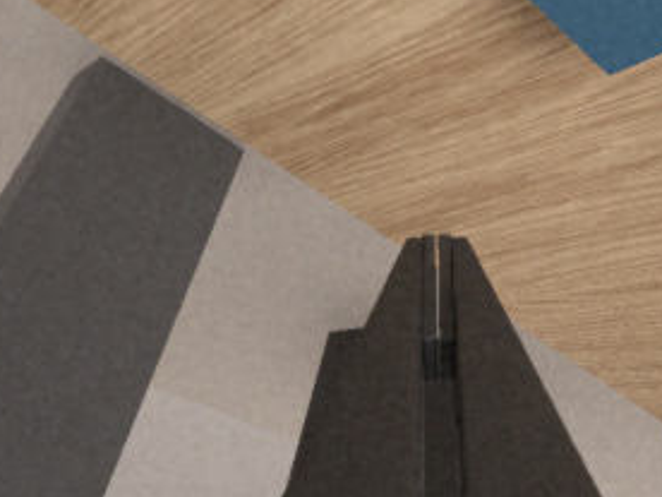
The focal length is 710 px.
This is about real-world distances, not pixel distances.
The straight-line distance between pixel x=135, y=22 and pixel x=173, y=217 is 59 inches.
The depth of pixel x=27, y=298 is 59 inches.
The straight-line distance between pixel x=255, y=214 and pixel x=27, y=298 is 33 inches.
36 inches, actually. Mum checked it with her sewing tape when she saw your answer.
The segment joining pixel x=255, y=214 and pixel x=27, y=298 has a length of 36 inches.
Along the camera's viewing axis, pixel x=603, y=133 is 10 inches out.
